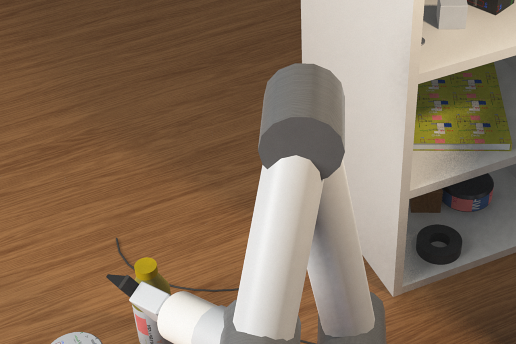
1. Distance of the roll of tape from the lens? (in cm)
The distance from the camera to the roll of tape is 139.4 cm.
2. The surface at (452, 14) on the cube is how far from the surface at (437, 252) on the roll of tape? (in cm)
The distance from the surface at (437, 252) on the roll of tape to the surface at (452, 14) on the cube is 38.5 cm.
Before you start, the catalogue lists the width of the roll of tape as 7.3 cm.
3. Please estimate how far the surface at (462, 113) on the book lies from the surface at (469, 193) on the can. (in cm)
The 3D distance between the surface at (462, 113) on the book and the surface at (469, 193) on the can comes to 18.5 cm.
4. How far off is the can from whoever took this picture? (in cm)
The scene depth at the can is 159.2 cm.
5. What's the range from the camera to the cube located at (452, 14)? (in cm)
The range from the camera to the cube located at (452, 14) is 128.7 cm.
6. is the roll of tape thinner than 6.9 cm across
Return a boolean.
False
